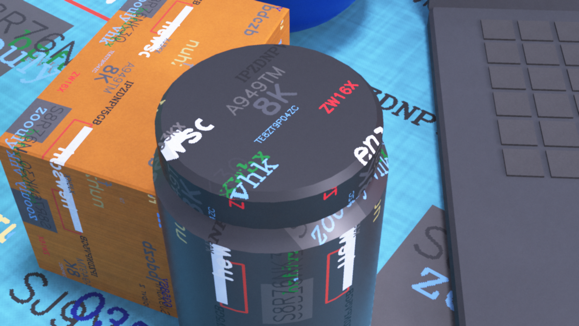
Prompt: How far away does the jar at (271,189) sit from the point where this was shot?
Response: 221 millimeters

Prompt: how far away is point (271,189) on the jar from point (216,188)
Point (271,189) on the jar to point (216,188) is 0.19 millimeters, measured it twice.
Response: That 0.19 millimeters doesn't fit this picture. I'd estimate 14 millimeters.

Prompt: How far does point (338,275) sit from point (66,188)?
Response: 107 millimeters

